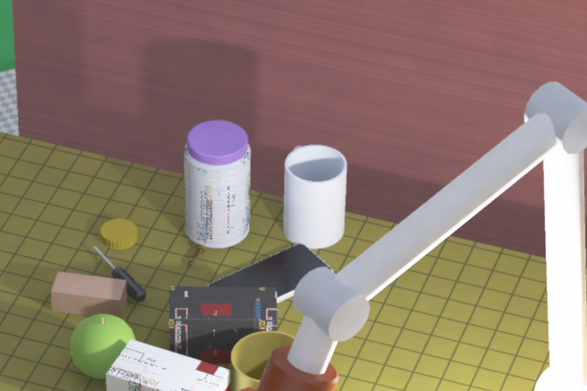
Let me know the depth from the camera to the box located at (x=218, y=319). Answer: 3.54m
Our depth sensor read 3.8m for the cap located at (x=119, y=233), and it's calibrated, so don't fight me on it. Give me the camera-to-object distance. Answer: 3.8m
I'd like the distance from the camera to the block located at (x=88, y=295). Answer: 3.68m
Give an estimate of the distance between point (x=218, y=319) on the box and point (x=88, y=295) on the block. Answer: 0.19m
